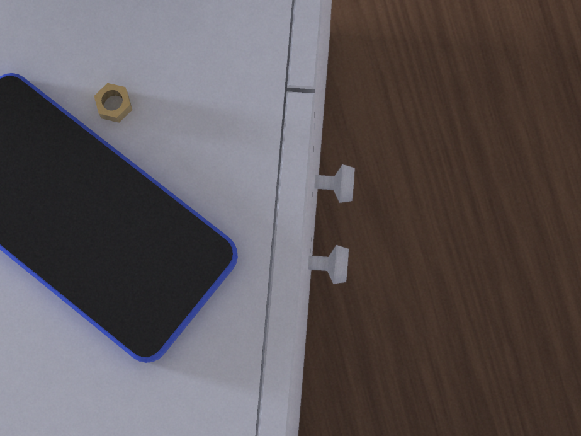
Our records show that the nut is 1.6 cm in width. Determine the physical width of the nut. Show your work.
Actual size ~ 1.6 cm (your figure)
No estimate is needed, so the answer is 1.6 cm.
